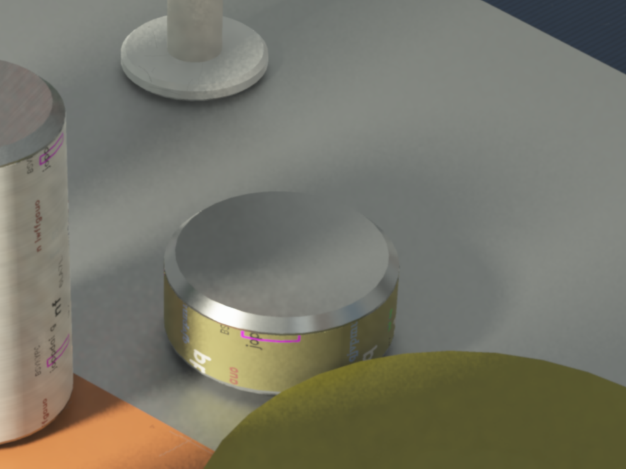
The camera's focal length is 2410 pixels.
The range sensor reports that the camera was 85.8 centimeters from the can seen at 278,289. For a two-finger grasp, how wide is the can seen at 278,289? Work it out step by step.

Distance from the camera = 85.8 cm (as stated)
Endpoints: (164, 293), (397, 293)
Apparent size = 397 - 164 = 233 px
True size = distance from the camera × apparent size / focal length = 85.8 × 233 / 2410 = 8.3 cm
